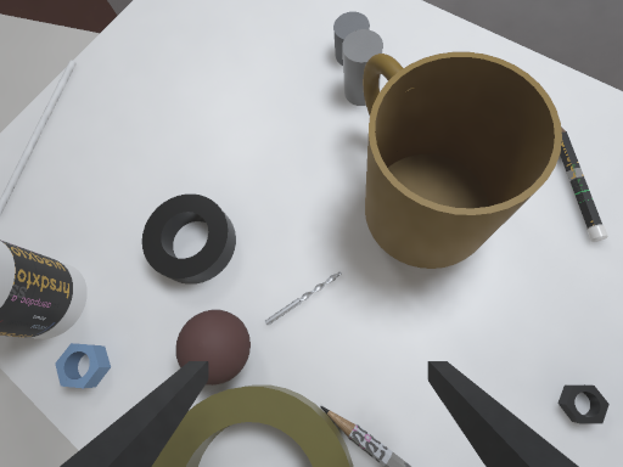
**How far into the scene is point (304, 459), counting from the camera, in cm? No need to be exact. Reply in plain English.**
I'd say 24 cm.

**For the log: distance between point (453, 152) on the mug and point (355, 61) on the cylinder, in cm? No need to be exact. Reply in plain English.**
Around 9 cm.

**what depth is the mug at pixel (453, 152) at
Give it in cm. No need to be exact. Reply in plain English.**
About 28 cm.

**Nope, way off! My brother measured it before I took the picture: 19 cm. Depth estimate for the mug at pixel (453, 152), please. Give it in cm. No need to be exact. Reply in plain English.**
That's given as 19 cm.

